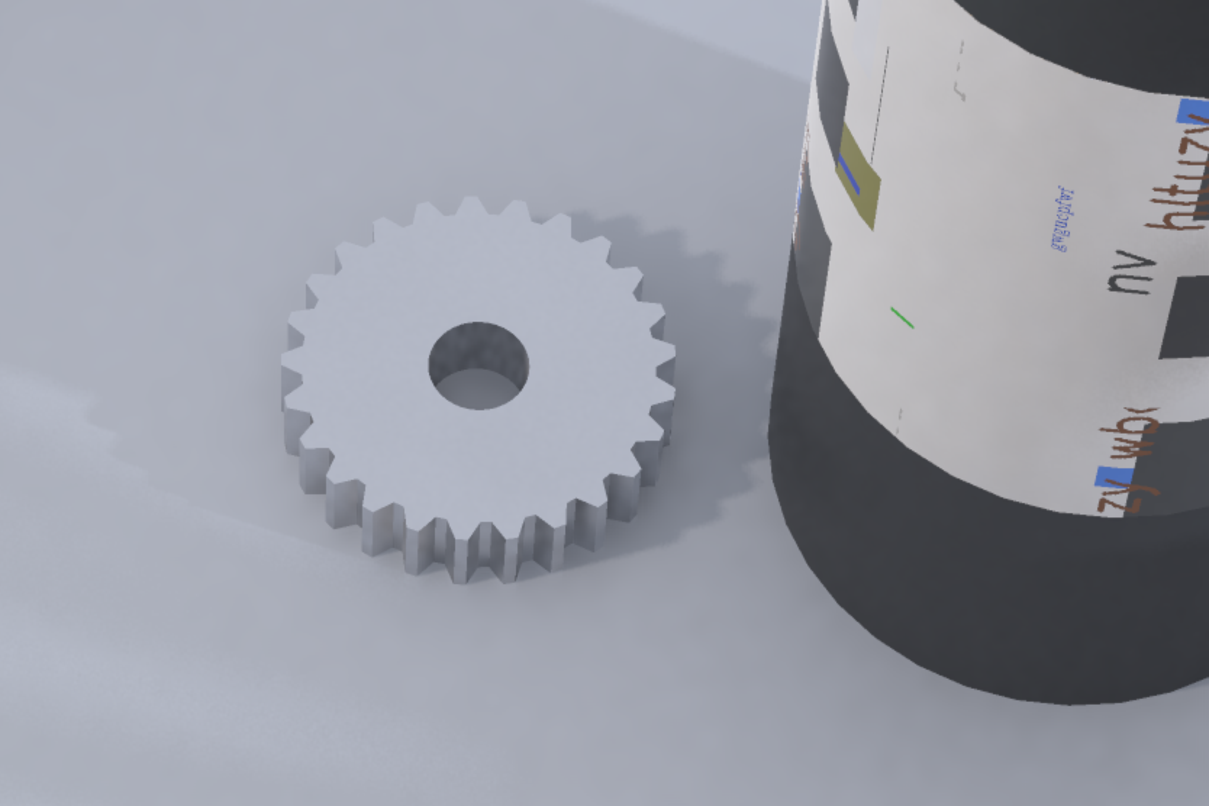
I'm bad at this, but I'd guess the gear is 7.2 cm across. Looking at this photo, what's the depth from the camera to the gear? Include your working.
Real size ≈ 4.0 cm
Edges: (281, 391), (674, 391)
Size in the image = 674 - 281 = 393 px
Focal length ≈ 6500 px
Distance from the camera = focal length × real size / size in the image = 6500 × 4.0 / 393 = 66.2 cm
